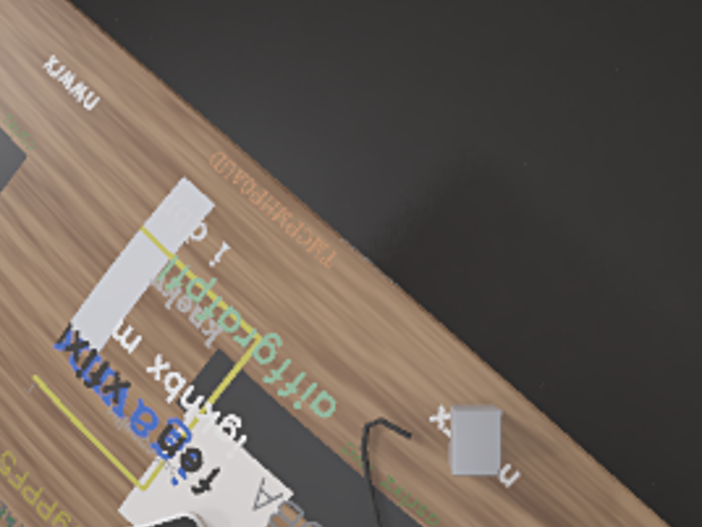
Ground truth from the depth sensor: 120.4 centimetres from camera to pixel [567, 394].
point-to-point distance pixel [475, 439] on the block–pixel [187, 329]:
20.4 centimetres
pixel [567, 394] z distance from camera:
120.4 centimetres
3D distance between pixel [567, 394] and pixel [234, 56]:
101.4 centimetres
